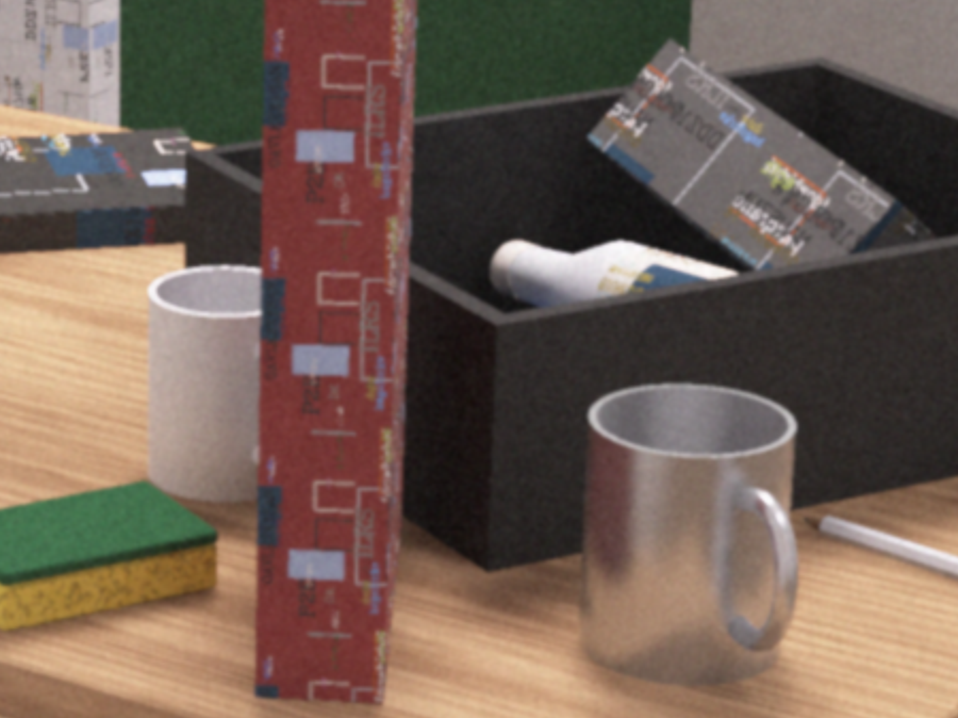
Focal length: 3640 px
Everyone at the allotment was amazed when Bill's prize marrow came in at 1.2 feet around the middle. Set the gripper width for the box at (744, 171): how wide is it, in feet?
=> roughly 0.2 feet
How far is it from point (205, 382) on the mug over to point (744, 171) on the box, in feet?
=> It's about 1.1 feet.
